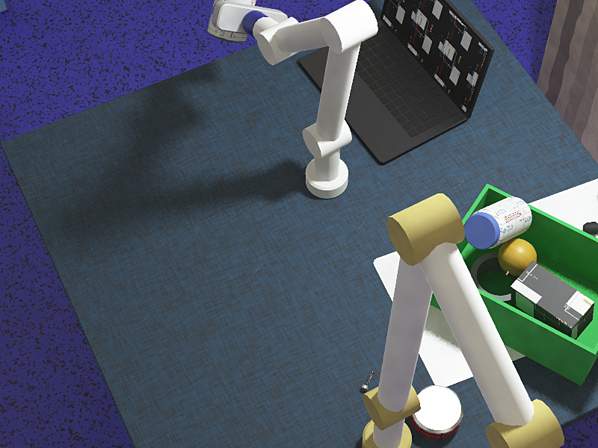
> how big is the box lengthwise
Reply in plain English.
Around 0.14 metres long.
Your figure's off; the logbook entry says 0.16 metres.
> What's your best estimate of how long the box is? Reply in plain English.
0.16 metres end to end.
